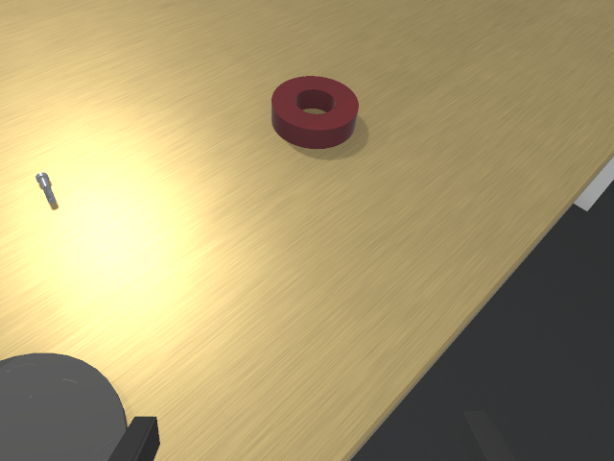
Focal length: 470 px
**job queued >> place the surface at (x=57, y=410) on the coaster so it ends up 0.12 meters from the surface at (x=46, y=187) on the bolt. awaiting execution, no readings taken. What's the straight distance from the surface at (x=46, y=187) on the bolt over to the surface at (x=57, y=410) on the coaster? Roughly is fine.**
0.16 meters

